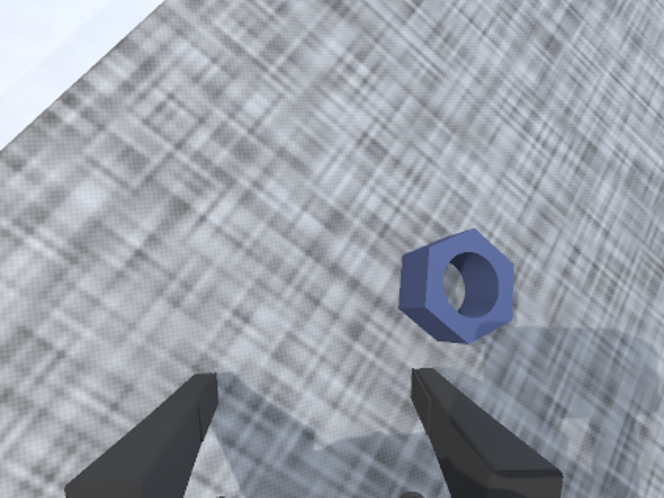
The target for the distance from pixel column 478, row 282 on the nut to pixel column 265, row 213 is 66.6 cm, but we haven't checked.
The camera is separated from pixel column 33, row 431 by 11.5 cm.
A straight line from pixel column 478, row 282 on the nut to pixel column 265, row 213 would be 9.1 cm long.
